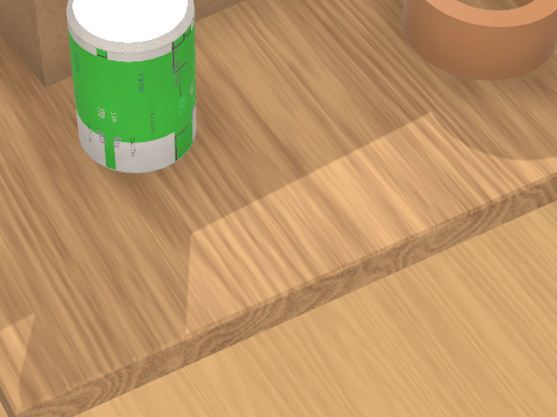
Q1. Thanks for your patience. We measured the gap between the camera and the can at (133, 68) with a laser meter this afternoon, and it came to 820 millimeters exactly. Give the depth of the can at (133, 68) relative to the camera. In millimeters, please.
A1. 820 millimeters

